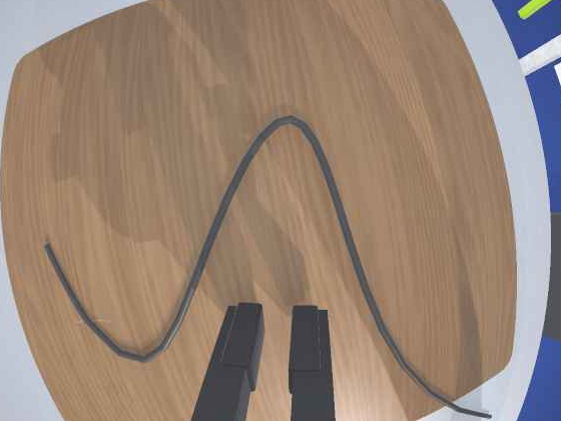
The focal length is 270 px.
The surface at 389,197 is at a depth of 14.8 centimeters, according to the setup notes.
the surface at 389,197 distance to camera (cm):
14.8
